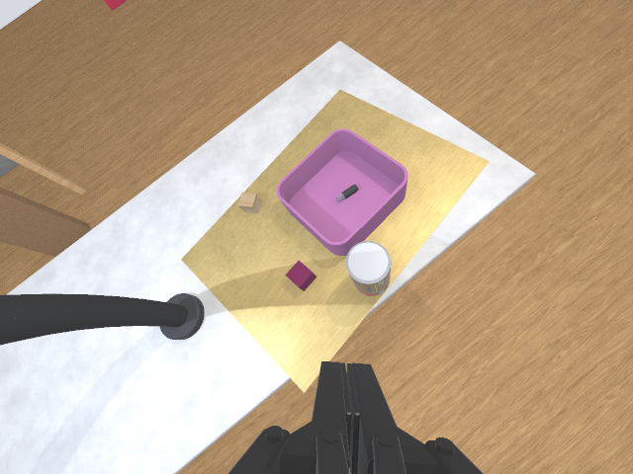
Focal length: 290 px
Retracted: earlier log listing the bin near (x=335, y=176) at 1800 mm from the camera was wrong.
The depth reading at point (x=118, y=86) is 2248 mm.
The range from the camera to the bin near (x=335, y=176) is 628 mm.
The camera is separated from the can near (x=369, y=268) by 422 mm.
